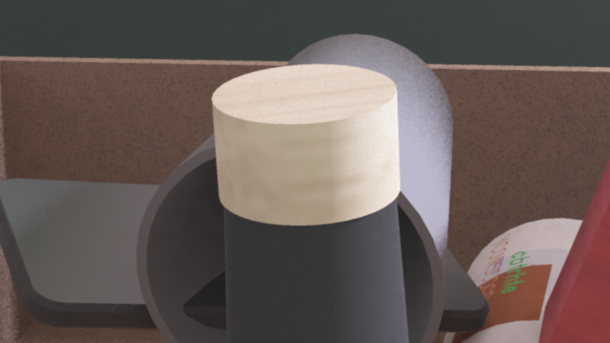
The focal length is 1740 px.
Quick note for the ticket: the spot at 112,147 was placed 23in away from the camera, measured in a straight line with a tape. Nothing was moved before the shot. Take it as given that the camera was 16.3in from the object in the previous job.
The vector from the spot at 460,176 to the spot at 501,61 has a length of 14.3in.
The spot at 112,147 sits 23in from the camera.
